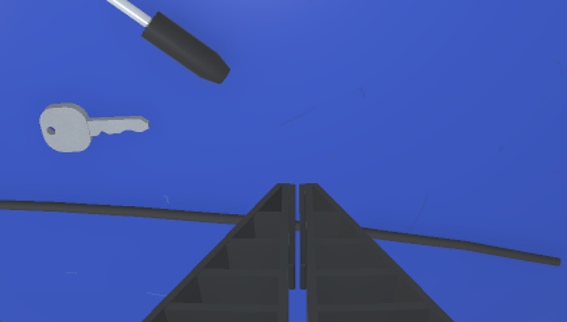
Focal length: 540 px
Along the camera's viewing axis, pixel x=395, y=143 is 21.6 centimetres out.
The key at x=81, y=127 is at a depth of 20.6 centimetres.
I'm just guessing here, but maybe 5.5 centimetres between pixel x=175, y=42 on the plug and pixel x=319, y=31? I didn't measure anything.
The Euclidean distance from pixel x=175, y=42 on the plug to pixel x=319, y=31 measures 5.1 centimetres.
